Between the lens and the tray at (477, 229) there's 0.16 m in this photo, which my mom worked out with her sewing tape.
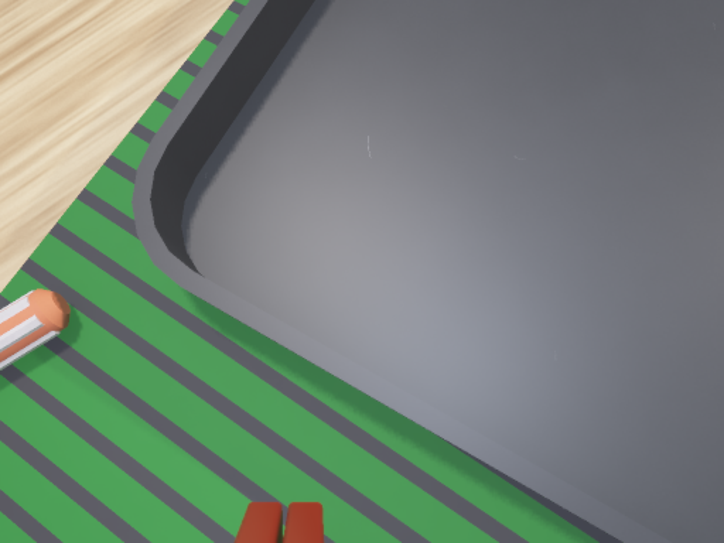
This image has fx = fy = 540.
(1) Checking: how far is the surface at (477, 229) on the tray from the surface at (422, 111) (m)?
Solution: 0.04 m.
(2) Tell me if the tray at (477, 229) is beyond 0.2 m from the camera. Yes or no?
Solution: No.
